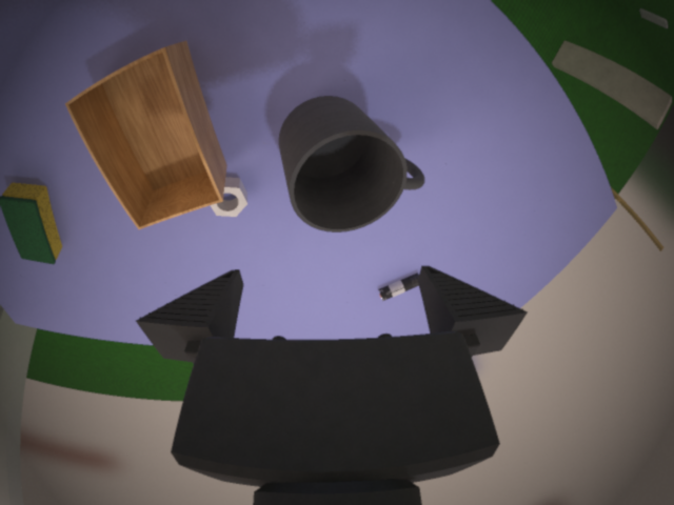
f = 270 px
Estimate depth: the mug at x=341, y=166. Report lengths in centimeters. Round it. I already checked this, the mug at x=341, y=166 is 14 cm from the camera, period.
14
